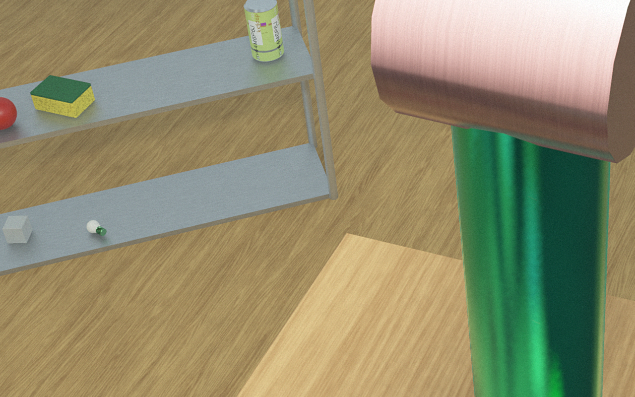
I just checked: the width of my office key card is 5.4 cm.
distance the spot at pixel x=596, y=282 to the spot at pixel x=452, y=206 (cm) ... 185
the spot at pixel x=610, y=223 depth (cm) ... 232.4
